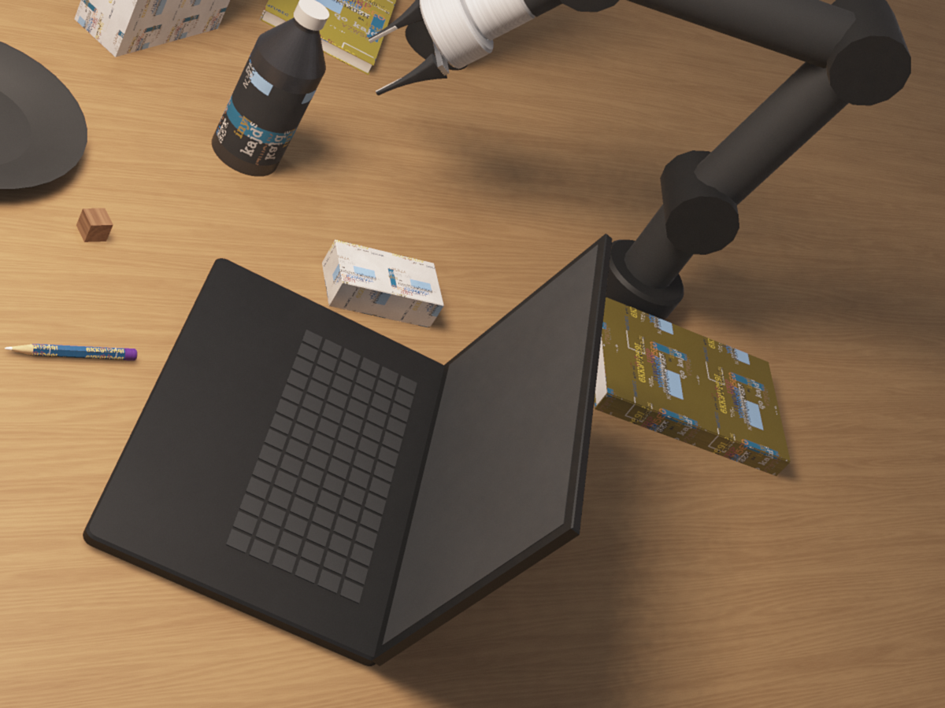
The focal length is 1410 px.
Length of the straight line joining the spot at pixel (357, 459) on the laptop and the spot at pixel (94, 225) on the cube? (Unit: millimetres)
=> 304 millimetres
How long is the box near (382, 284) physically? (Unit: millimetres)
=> 114 millimetres
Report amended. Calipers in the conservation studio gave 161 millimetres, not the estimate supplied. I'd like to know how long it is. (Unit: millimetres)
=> 161 millimetres
